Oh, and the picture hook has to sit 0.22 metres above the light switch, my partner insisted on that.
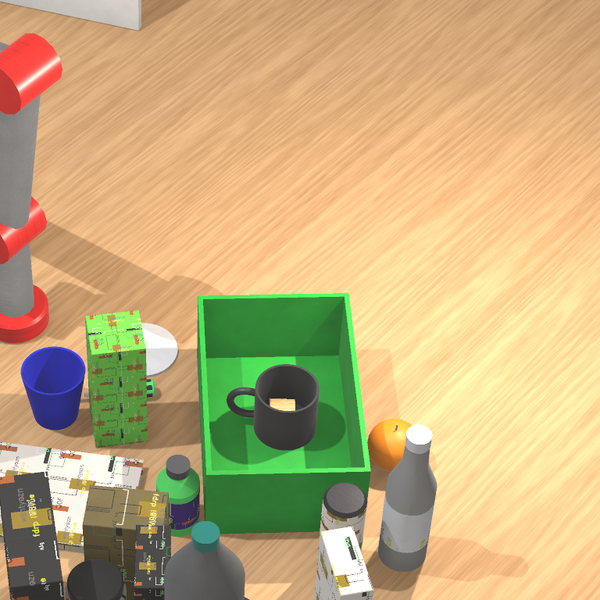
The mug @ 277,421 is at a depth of 2.45 metres.
